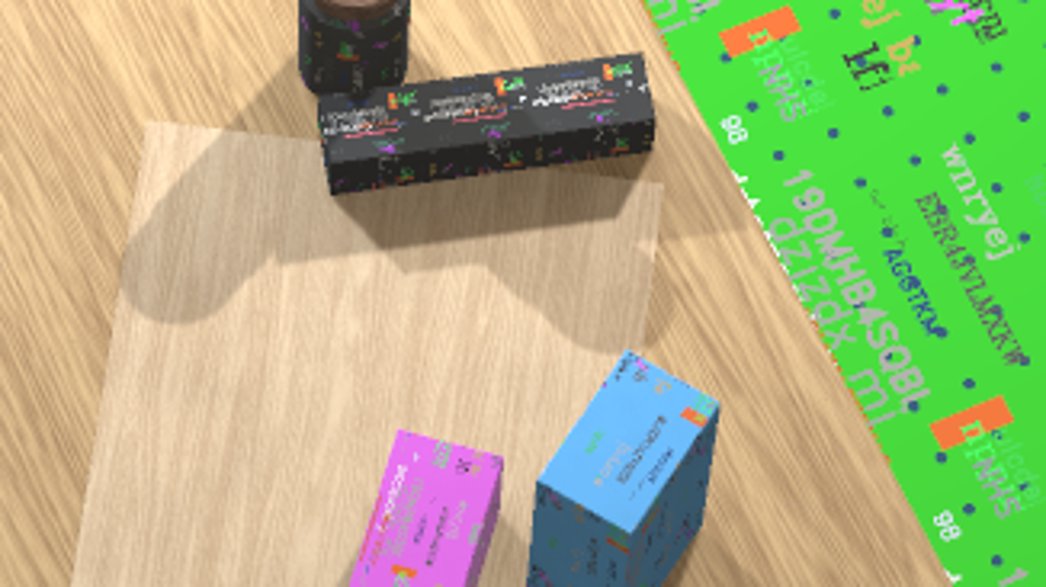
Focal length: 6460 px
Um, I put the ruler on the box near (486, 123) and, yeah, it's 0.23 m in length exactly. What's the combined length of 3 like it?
Going by the figure you gave, it's 0.69 m.
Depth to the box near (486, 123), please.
It's 4.48 m away.
